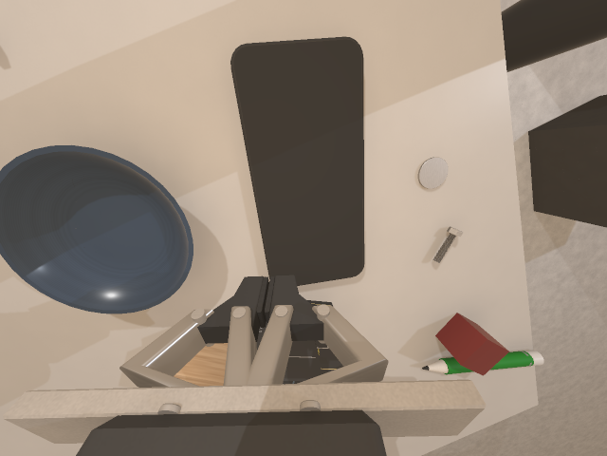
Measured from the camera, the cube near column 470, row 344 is 19 centimeters away.
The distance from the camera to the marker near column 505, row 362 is 23 centimeters.
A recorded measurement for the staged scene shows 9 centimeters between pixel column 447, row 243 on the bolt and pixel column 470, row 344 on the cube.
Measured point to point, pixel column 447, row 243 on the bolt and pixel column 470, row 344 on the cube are 9 centimeters apart.
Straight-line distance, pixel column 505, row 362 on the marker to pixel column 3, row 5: 43 centimeters.
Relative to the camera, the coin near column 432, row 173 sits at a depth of 15 centimeters.
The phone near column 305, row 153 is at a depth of 13 centimeters.
